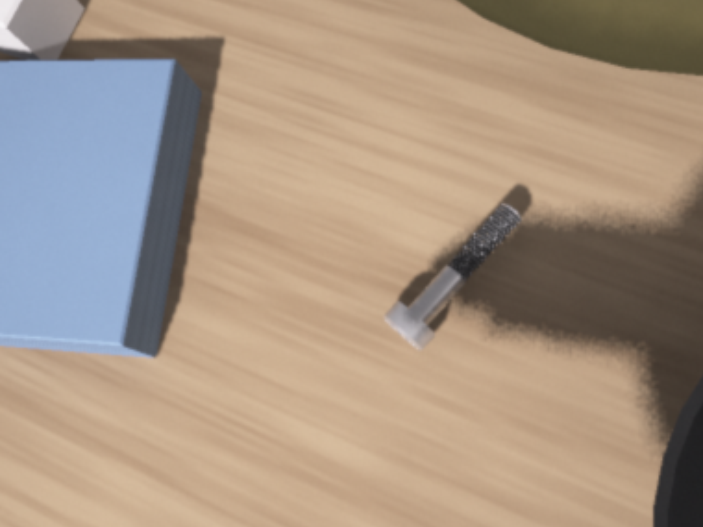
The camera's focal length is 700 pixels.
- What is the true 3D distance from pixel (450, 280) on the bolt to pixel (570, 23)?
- around 0.082 m
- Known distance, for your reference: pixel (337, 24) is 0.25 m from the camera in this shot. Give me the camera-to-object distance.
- 0.25 m
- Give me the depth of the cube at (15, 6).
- around 0.25 m
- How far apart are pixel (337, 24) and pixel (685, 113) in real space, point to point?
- around 0.118 m
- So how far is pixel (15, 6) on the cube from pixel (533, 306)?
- around 0.197 m
